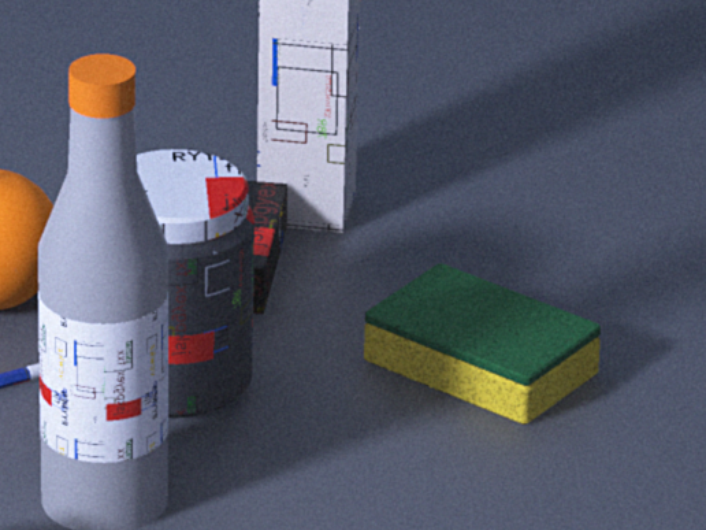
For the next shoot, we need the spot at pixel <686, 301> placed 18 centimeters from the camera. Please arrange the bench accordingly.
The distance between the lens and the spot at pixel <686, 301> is 253 centimeters.
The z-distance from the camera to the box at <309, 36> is 253 centimeters.
